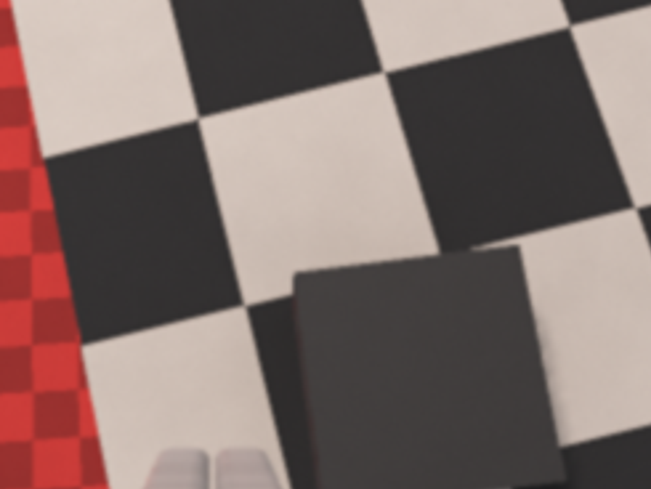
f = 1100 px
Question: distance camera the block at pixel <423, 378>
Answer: Its depth is about 21cm.

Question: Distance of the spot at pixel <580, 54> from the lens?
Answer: I'd estimate 26.9cm.

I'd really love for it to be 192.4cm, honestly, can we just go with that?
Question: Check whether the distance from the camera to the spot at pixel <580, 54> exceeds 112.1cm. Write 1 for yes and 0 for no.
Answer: 0

